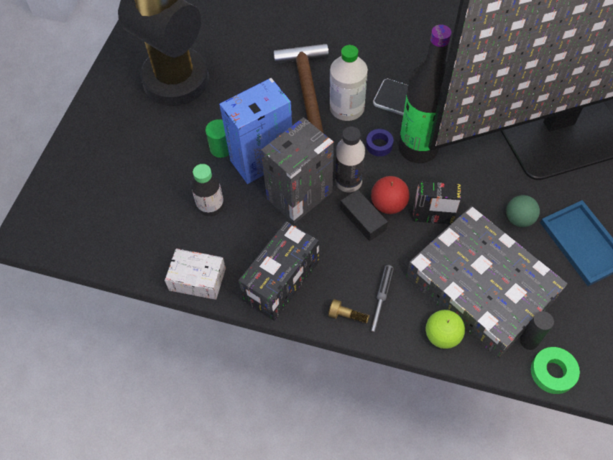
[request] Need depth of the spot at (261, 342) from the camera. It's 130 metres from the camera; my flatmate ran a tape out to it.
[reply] Roughly 1.94 metres. The 130 metres figure must have the wrong number or unit.
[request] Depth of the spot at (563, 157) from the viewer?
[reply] 1.33 metres
